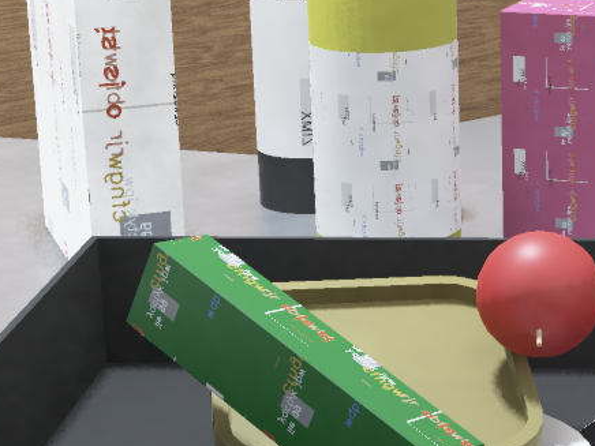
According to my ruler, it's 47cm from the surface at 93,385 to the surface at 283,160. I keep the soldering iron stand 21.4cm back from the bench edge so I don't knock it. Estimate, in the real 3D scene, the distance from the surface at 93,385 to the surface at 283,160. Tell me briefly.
Based on your figure, 47cm.
